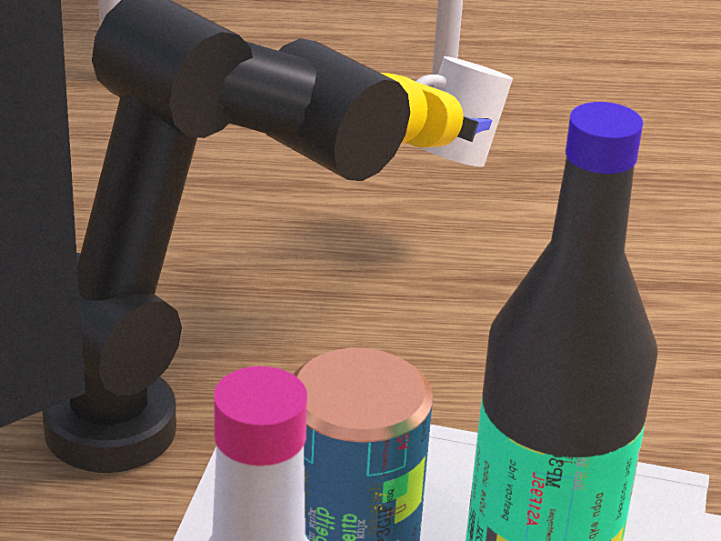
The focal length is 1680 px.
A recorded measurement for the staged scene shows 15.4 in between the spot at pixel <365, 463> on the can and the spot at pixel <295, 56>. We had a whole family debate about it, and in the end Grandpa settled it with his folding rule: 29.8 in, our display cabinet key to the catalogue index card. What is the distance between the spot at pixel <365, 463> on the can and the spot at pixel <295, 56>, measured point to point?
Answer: 15.4 in
